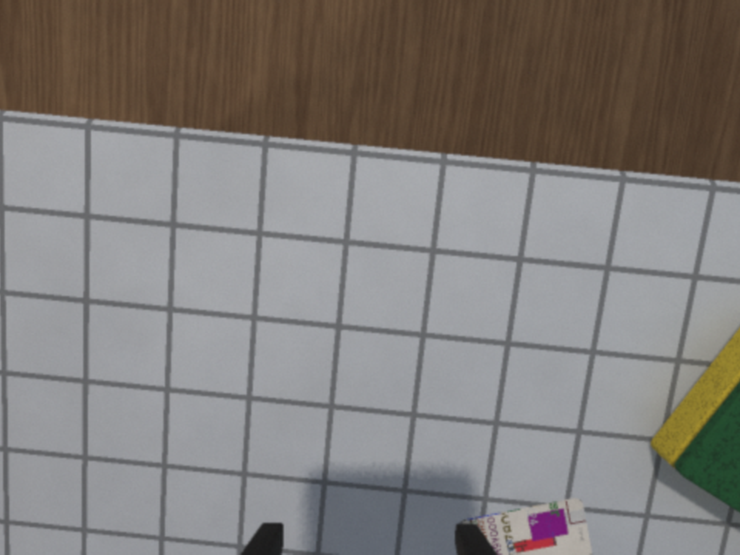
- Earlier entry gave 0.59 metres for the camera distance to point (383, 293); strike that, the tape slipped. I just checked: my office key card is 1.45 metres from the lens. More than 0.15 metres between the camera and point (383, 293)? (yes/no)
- yes
